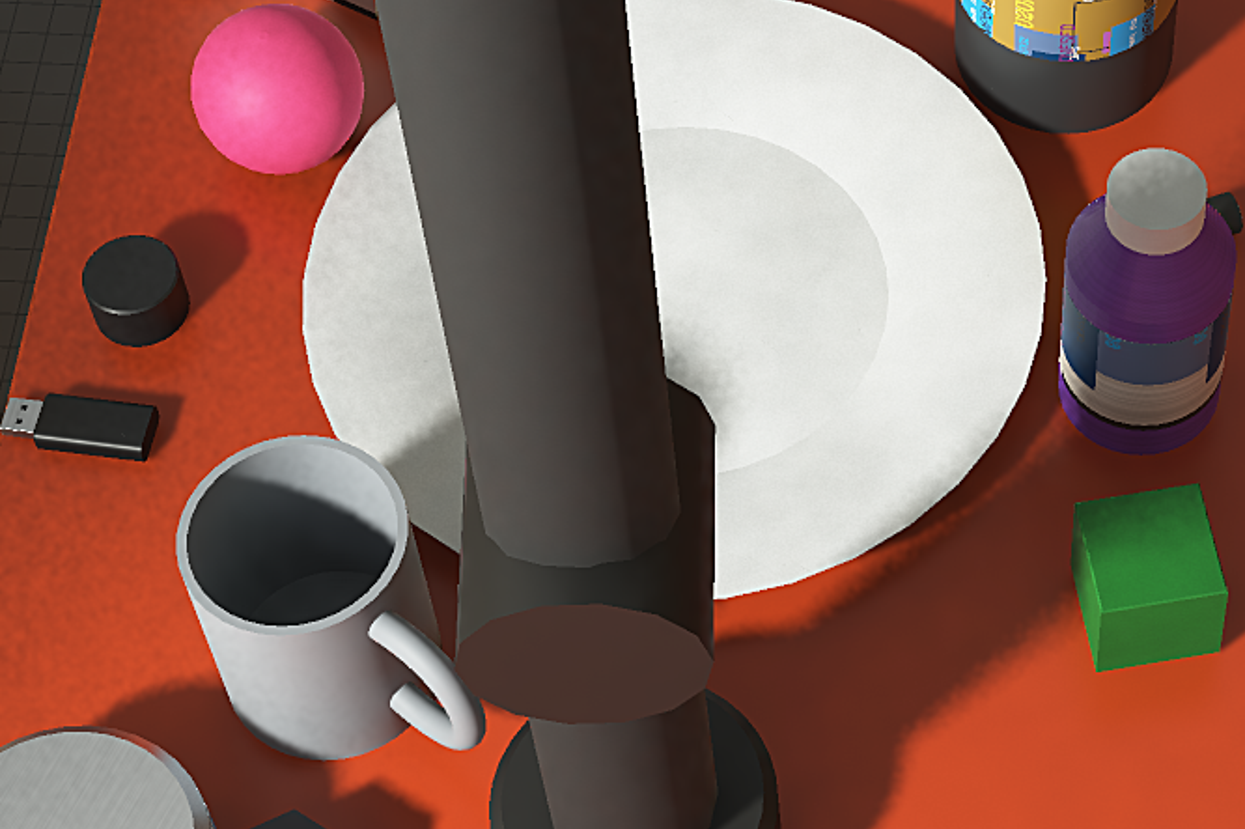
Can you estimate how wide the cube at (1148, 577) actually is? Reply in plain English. I'd estimate 44 millimeters.
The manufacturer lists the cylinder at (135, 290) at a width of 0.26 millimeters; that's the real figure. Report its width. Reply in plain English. I think there's been a mix-up: it looks like 30 millimeters, not 0.26 millimeters.
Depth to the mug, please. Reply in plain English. About 1057 millimeters from the camera.
